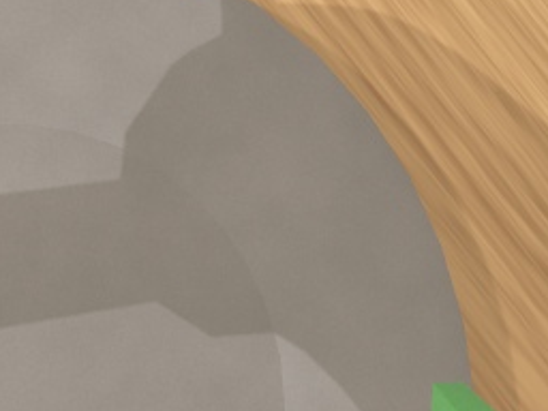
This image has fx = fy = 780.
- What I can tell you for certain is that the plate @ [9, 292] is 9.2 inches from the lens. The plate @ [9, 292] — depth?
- 9.2 inches
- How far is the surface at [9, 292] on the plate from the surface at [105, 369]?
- about 1.5 inches
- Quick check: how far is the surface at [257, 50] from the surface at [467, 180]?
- about 4.1 inches
